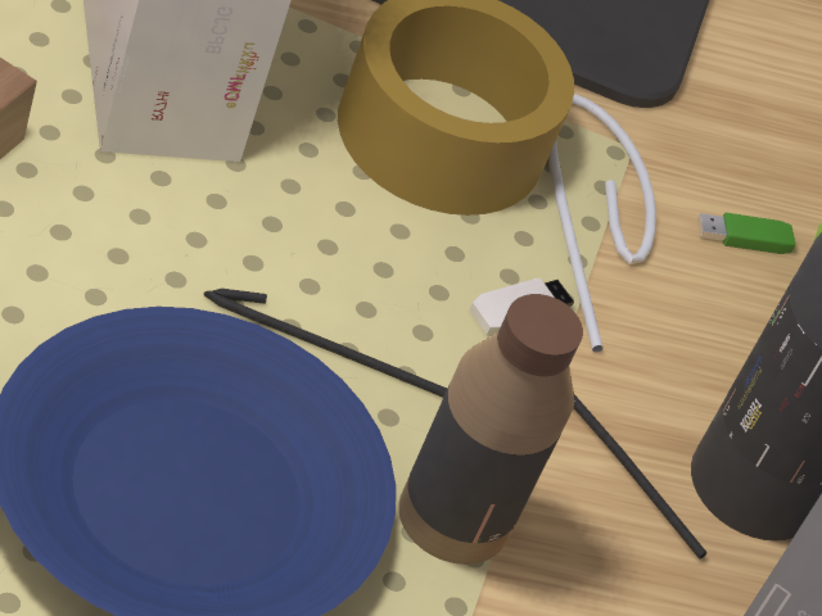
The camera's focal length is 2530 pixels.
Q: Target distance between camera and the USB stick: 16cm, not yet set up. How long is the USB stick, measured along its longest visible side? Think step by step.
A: Depth: about 119.6 cm
Opposite edges: (699, 225), (794, 239)
Span in pixels = sqrt((794 - 699)^2 + (239 - 225)^2) = 96 px
True span = depth * span in pixels / focal length = 119.6 * 96 / 2530 = 4.5 cm
